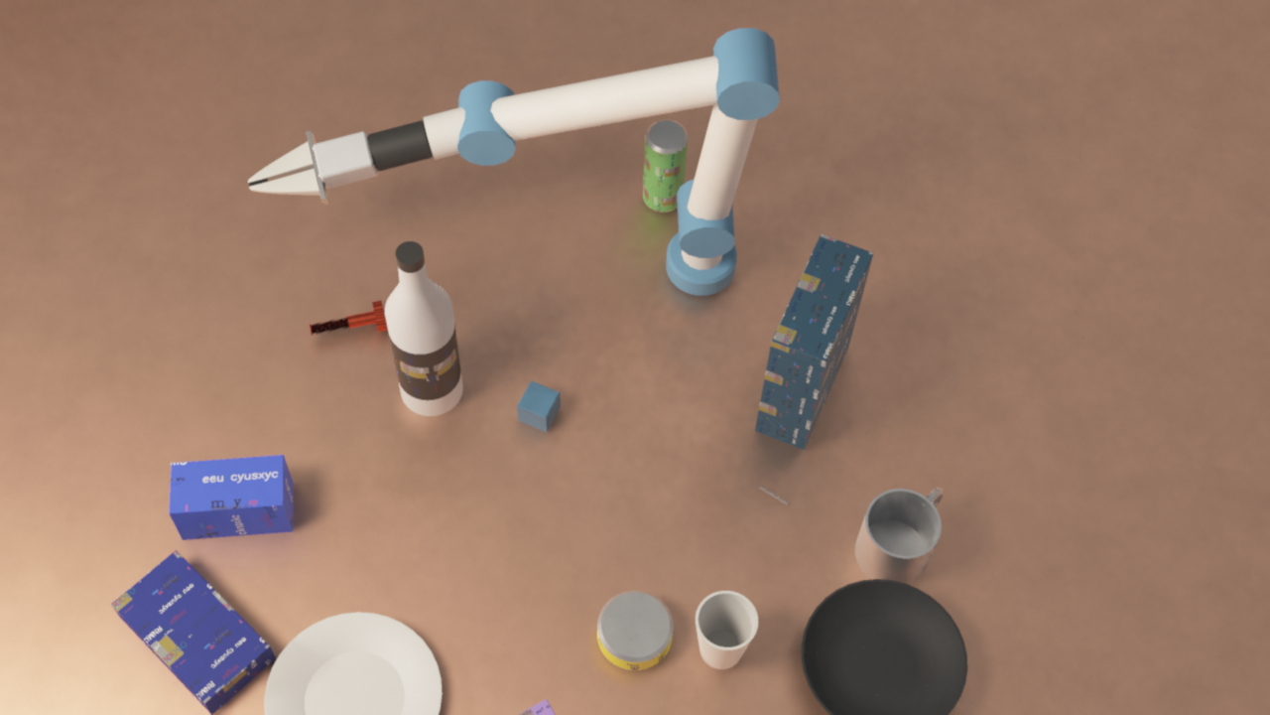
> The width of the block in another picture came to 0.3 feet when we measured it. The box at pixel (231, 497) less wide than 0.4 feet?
Yes.
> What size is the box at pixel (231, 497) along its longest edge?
Approx. 0.4 feet.
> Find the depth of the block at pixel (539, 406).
Approx. 6.6 feet.
